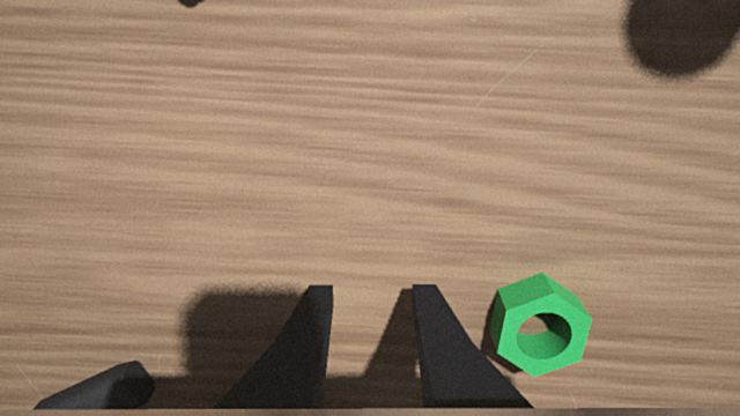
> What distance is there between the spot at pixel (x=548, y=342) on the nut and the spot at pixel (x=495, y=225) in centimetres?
4.2 centimetres.
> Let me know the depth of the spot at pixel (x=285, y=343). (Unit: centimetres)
13.8 centimetres.
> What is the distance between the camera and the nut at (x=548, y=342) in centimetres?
18.3 centimetres.
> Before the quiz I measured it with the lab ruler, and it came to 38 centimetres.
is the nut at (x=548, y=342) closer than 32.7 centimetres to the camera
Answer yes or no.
No.
